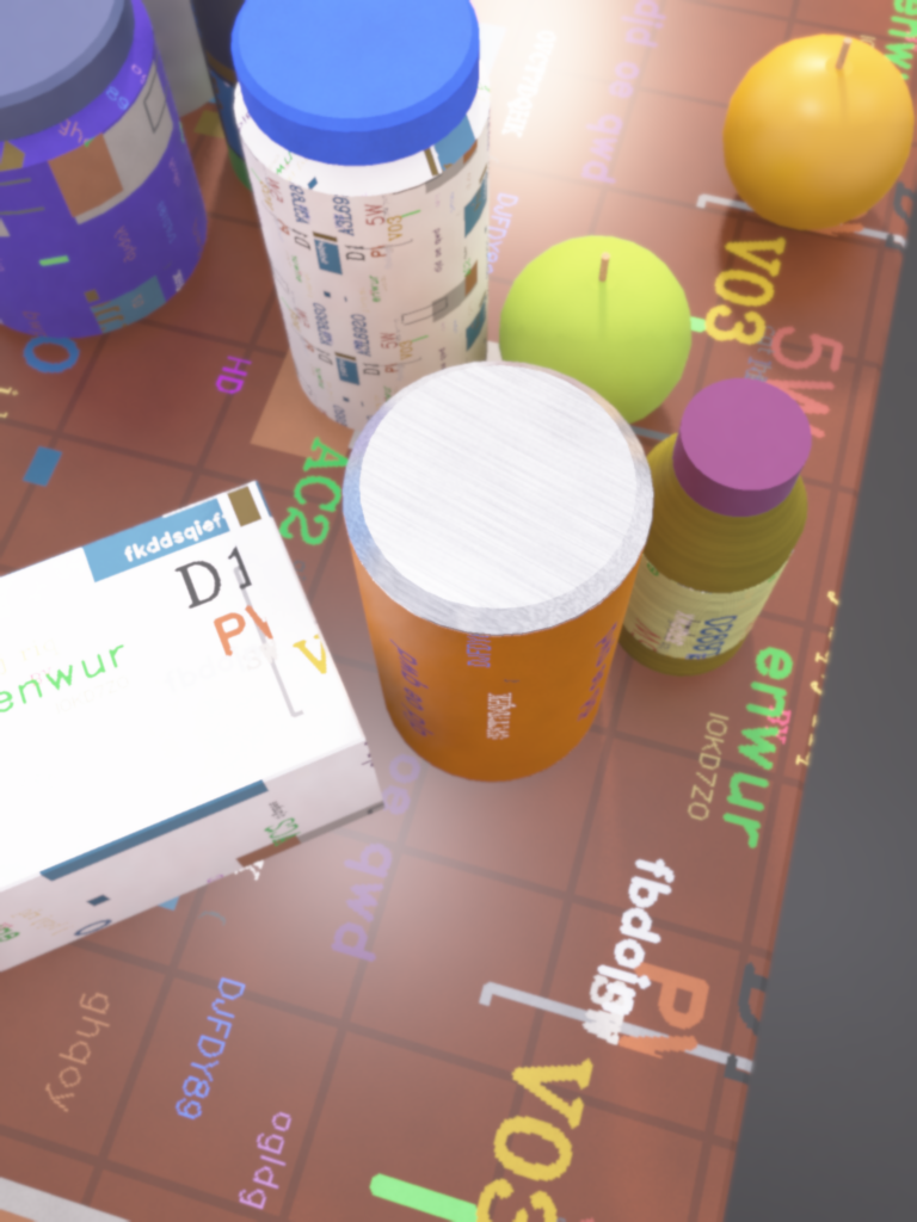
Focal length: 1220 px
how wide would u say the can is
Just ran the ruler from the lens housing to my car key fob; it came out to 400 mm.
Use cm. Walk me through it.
Distance from the camera ≈ 26.3 cm
Edges: (346, 528), (626, 608)
Size in pixels = sqrt((626 - 346)^2 + (608 - 528)^2) = 291 px
Real size = distance from the camera * size in pixels / focal length = 26.3 * 291 / 1220 = 6.3 cm
